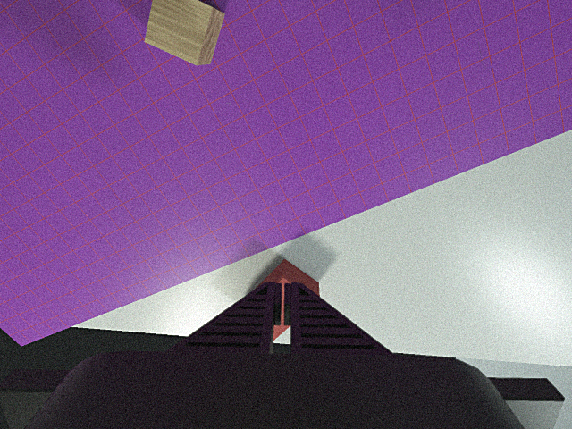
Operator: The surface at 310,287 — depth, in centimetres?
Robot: 20.2
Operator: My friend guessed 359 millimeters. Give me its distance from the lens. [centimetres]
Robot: 20.2
